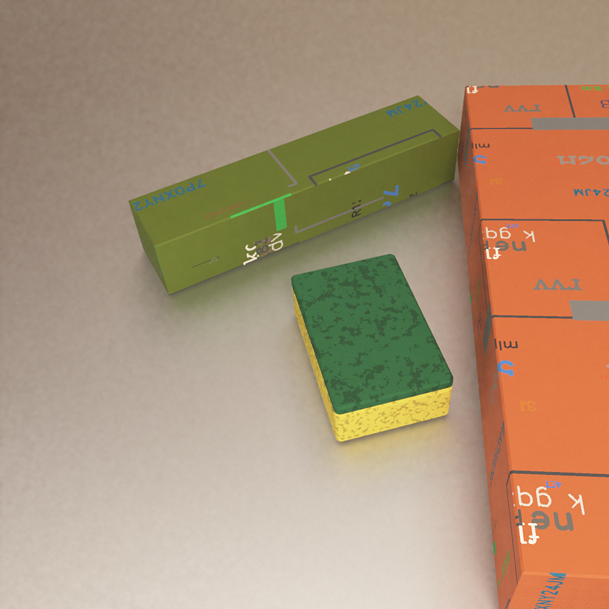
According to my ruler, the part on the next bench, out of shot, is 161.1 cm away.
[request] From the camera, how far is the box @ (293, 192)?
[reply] 41.8 cm.
